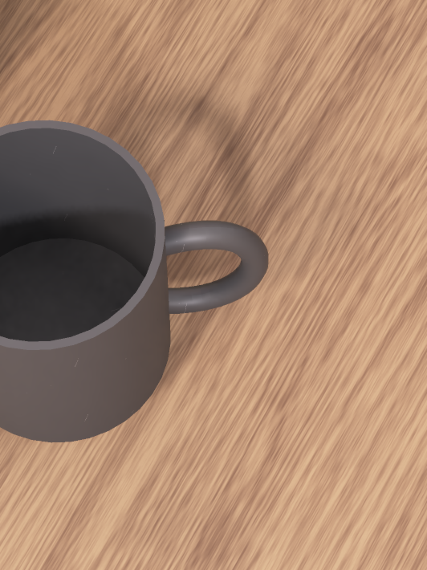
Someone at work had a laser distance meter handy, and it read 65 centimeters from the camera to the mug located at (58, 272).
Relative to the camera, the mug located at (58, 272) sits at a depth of 65 centimeters.
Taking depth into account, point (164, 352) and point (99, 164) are 7 centimeters apart.
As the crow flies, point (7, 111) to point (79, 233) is 5 centimeters.
